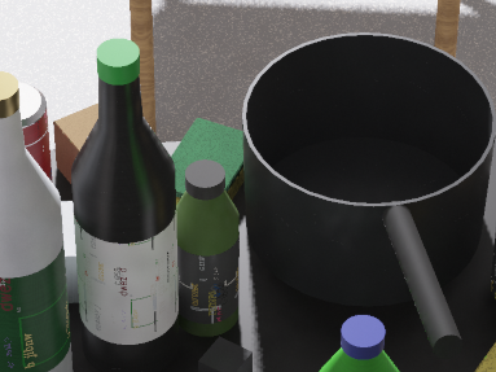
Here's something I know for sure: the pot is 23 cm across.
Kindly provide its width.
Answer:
23 cm
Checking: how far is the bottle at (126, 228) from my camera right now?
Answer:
216 cm from the camera.
